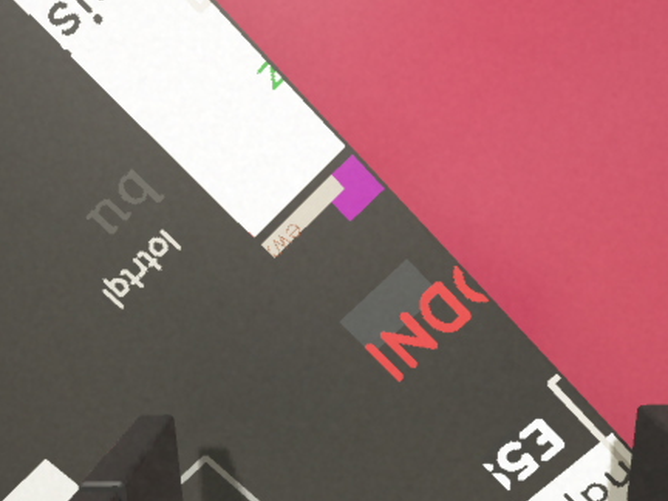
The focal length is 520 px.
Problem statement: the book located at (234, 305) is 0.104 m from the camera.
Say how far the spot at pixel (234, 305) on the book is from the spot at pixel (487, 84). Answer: 0.069 m
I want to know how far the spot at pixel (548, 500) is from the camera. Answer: 0.106 m
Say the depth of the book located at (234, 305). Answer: 0.104 m
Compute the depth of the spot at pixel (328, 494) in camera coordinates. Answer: 0.109 m
